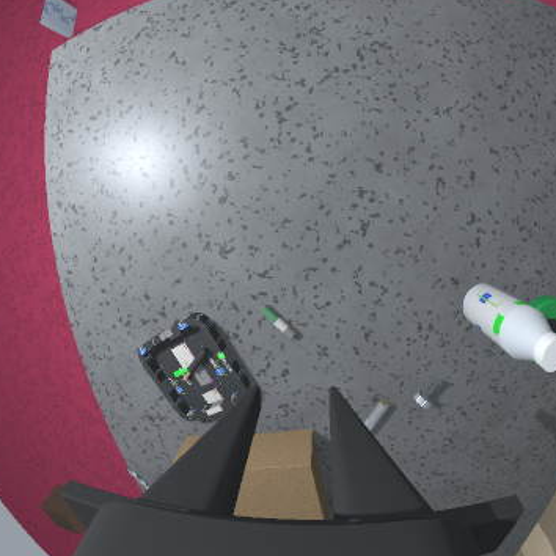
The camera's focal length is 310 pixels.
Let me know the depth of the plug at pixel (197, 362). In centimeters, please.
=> approximately 35.3 cm
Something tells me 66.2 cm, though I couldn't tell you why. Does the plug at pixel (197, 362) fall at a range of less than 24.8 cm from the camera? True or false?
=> false
